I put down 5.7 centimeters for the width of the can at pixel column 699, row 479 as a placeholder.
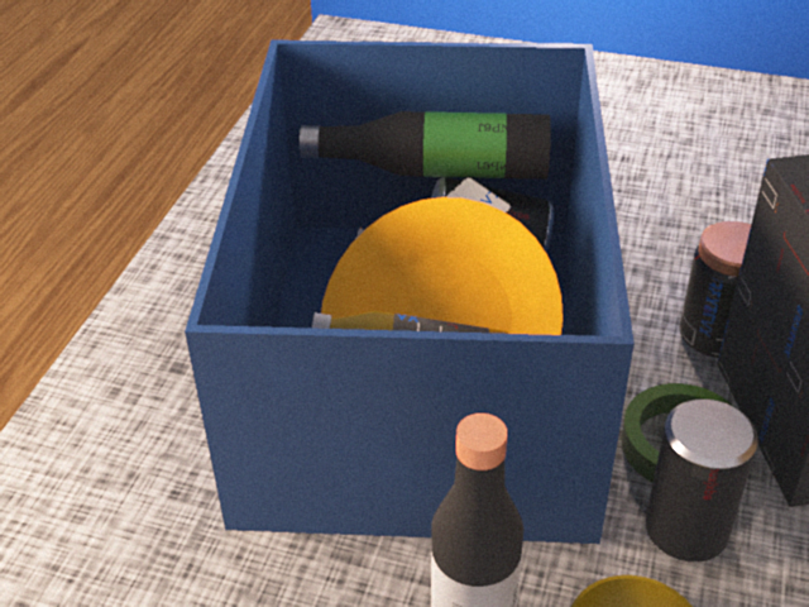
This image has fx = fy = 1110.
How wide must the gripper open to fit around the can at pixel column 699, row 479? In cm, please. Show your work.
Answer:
Distance ≈ 81.7 cm
Endpoints: (657, 468), (743, 494)
Size in the image = sqrt((743 - 657)^2 + (494 - 468)^2) = 90 px
Physical size = distance * size in the image / focal length = 81.7 * 90 / 1110 = 6.6 cm
